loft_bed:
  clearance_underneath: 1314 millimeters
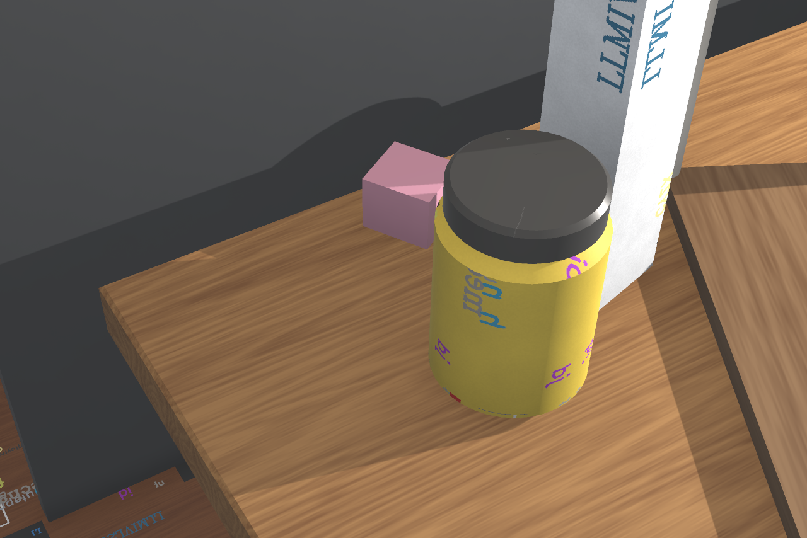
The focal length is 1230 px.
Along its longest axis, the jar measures 106 millimeters.
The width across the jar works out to 60 millimeters.
